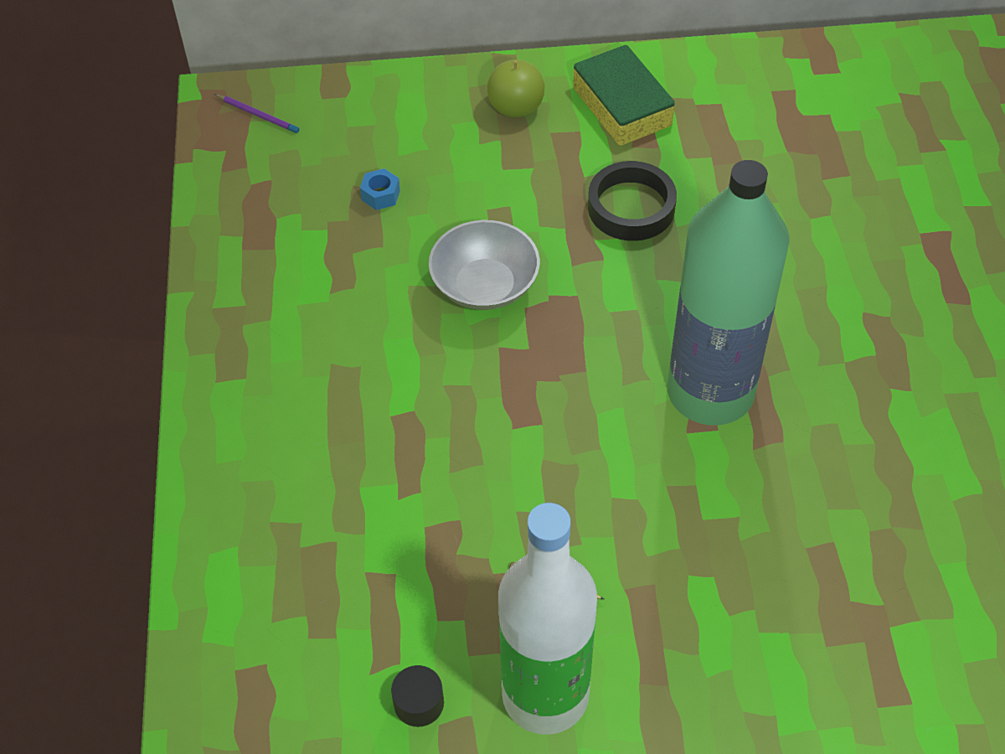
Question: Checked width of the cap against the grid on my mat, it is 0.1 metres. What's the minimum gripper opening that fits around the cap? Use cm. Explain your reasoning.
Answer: True size = 10.0 cm (from the question)
Answer: 10.0 cm
